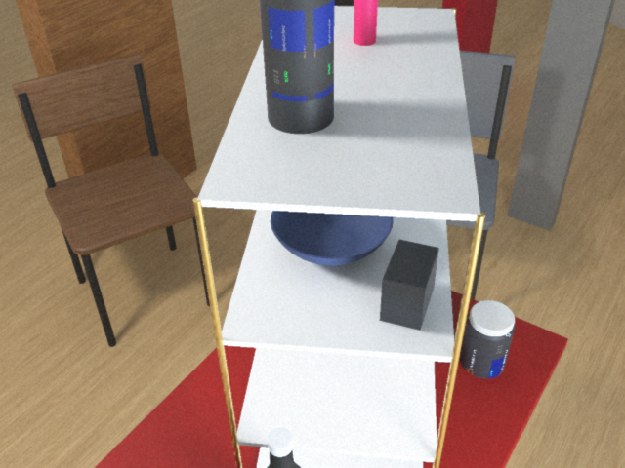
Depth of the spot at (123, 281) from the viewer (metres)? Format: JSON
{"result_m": 2.658}

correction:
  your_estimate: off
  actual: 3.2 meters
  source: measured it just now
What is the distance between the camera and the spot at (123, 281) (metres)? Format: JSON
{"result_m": 3.2}

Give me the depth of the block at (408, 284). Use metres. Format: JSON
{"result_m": 0.91}

